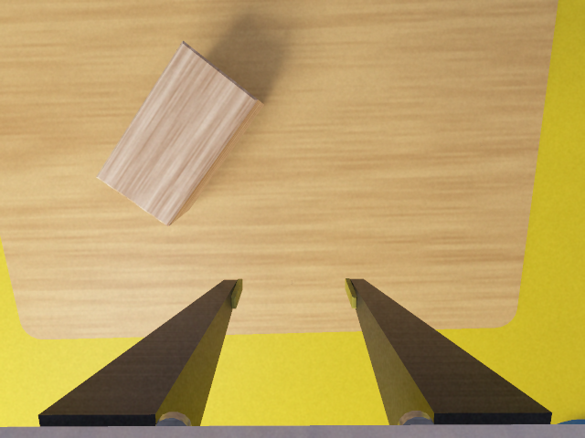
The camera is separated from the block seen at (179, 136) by 20 cm.
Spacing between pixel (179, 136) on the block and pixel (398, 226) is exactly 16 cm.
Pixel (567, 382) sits 30 cm from the camera.
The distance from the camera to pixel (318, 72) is 24 cm.
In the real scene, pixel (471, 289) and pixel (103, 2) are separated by 32 cm, point to point.
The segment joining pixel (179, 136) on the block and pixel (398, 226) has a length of 16 cm.
